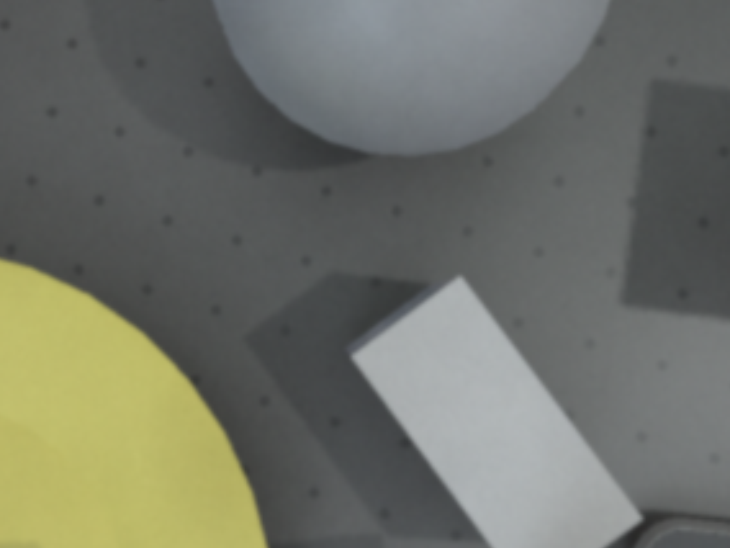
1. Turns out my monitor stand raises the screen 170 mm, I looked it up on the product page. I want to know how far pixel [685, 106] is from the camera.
180 mm.
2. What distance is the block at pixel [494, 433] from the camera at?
It's 139 mm away.
